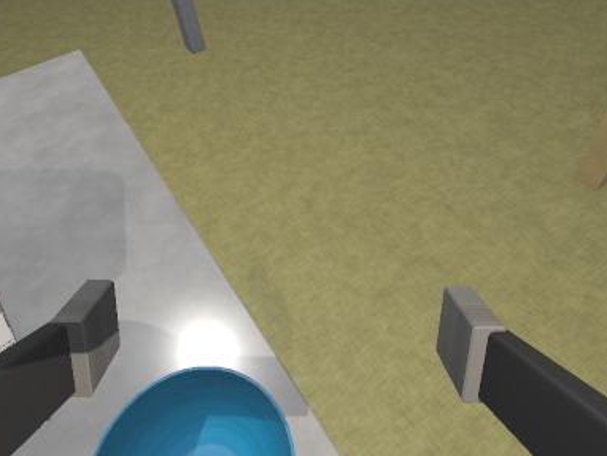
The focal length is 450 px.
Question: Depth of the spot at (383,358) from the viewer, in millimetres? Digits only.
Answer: 1198

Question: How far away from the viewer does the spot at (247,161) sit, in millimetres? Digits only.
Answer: 1724

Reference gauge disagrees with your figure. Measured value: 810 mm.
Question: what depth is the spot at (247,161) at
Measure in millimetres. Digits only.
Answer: 810

